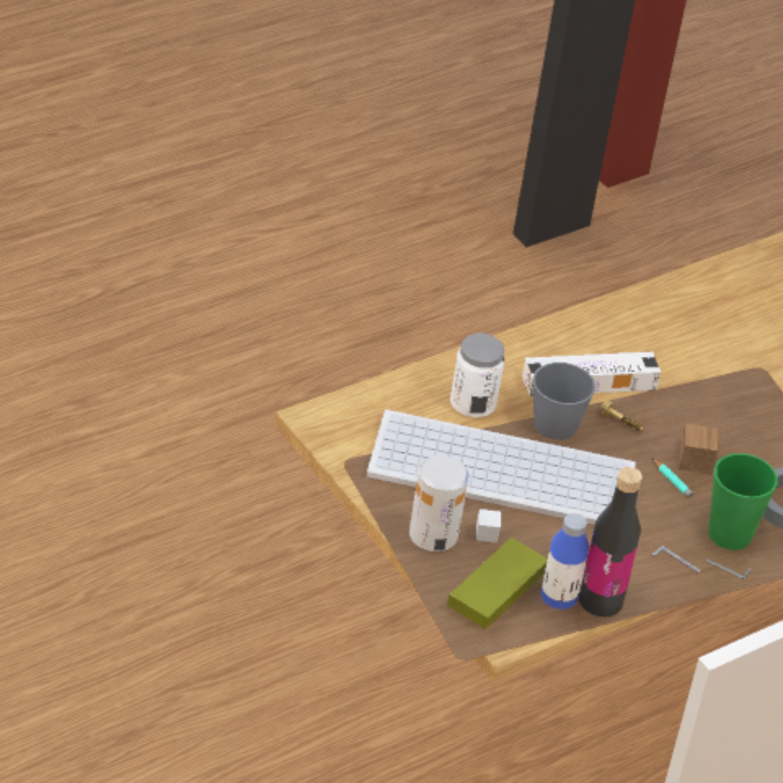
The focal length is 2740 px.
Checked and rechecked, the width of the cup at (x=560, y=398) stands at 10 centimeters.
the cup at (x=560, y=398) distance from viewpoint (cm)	504
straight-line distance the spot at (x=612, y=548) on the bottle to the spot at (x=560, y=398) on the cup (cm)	53
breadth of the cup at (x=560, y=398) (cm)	10
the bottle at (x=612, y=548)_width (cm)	7
